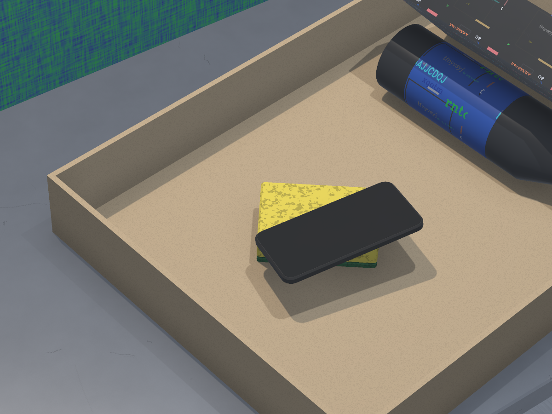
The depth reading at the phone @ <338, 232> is 4.6 ft.
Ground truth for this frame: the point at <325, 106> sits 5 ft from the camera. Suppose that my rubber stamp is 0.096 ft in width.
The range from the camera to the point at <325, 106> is 5 ft.
